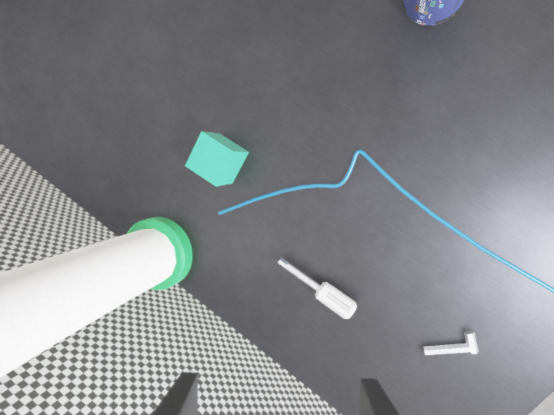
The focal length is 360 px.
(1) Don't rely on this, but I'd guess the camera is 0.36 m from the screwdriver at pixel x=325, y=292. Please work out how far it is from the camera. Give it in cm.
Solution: 37.8 centimetres
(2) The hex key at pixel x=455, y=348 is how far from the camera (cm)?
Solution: 35.8 centimetres
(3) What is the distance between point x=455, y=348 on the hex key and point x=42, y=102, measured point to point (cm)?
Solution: 58.3 centimetres
